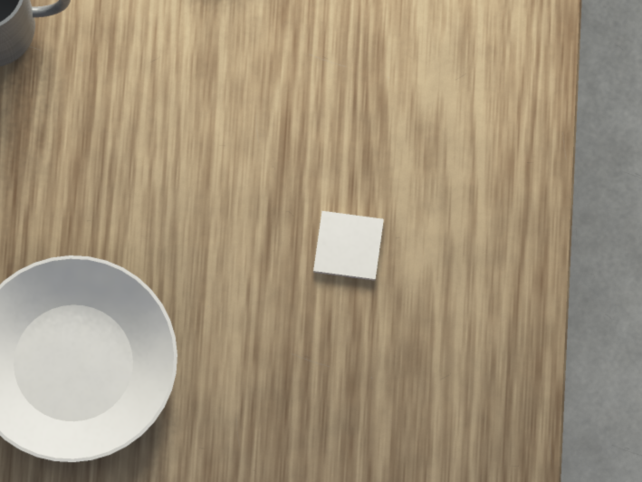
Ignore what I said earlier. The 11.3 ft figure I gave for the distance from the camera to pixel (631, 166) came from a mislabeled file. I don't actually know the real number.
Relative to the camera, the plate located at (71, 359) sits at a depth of 11.1 ft.
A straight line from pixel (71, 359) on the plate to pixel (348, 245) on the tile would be 0.9 ft long.
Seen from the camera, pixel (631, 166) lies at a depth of 13.7 ft.
